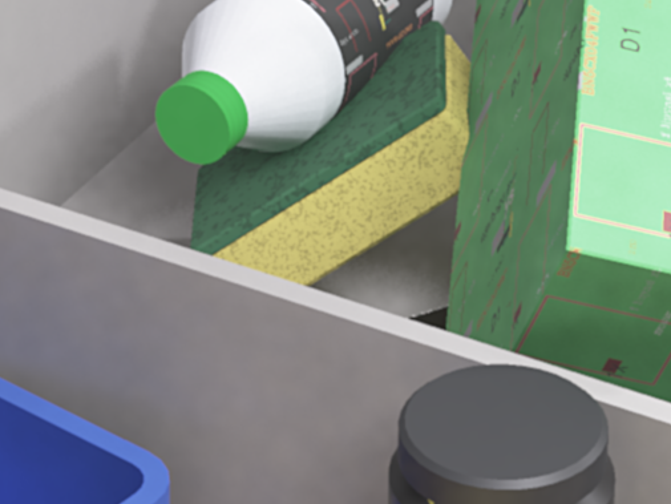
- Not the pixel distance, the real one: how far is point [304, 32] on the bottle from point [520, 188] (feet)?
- roughly 0.5 ft
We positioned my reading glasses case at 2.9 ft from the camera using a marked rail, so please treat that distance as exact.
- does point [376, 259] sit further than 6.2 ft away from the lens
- no
